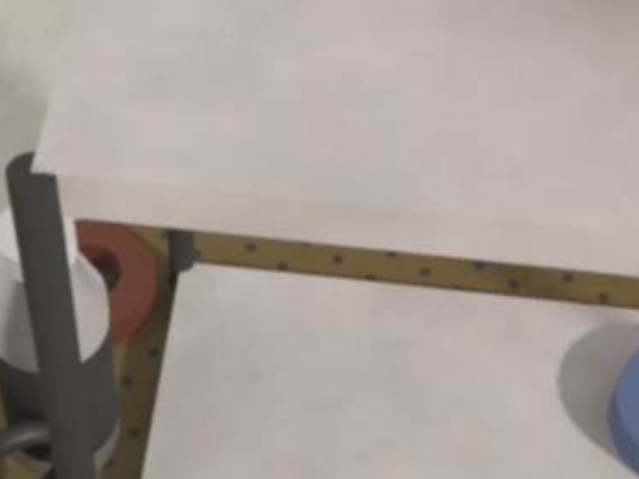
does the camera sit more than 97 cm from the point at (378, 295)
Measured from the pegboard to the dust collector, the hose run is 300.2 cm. Nope
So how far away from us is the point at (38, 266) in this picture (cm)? 38 cm
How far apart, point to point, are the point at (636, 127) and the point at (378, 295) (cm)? 35.1 cm
